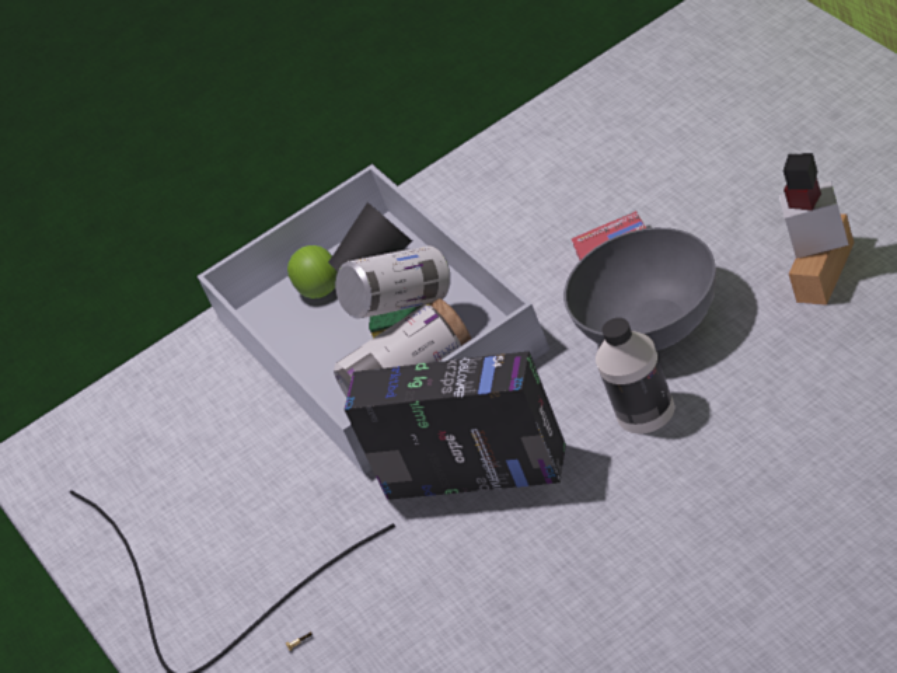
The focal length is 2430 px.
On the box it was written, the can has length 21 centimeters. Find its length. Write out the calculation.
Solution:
True size ≈ 21.0 cm, as given
No estimate is needed, so the answer is 21.0 cm.
